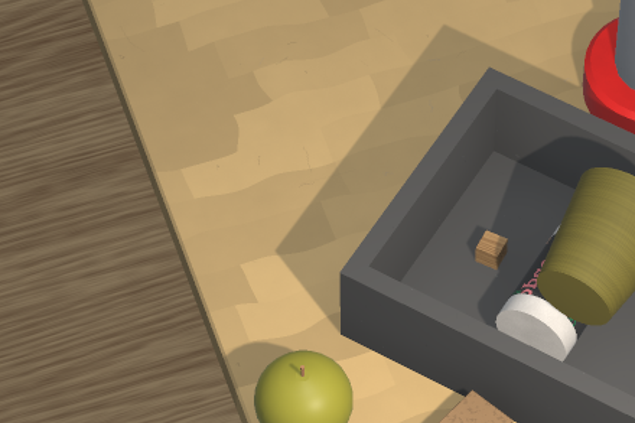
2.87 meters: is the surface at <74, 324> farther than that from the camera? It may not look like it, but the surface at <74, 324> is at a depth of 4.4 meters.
Yes
